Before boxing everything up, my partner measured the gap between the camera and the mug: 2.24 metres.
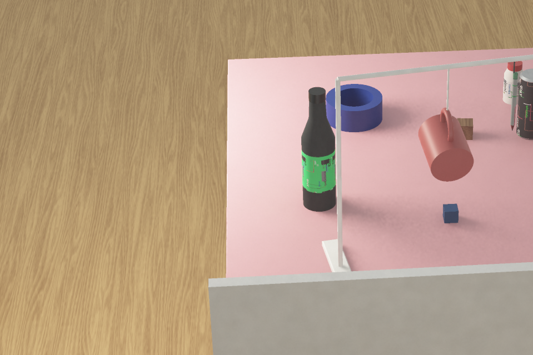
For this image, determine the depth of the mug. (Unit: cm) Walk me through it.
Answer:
Depth ≈ 224.0 cm (given)
Answer: 224.0 cm
